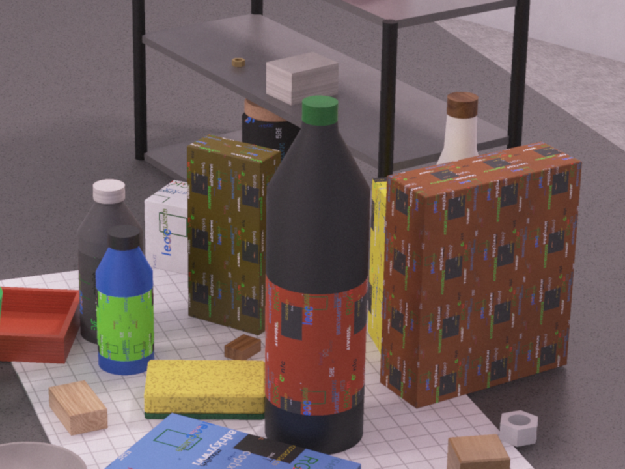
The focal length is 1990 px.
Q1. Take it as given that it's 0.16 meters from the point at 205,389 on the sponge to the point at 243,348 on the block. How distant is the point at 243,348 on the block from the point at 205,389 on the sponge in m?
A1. 0.16 meters, as you mentioned.

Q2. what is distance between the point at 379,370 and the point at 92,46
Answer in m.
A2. I get 1.44 meters.

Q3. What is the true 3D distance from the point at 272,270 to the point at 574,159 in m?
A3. 0.44 meters

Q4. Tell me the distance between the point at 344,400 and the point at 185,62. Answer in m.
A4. It comes to 0.89 meters.

